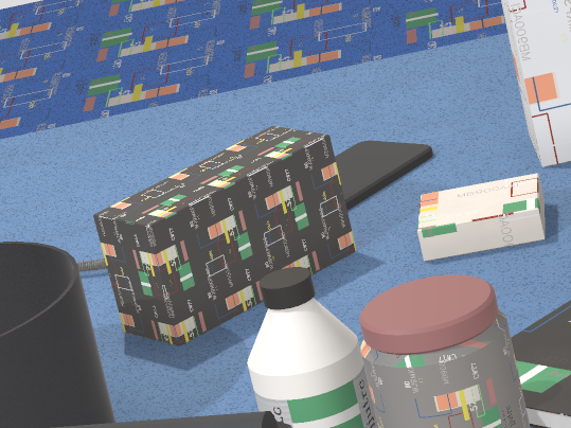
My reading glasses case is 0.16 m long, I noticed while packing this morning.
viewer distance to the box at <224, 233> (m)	2.1
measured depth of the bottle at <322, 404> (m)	1.73
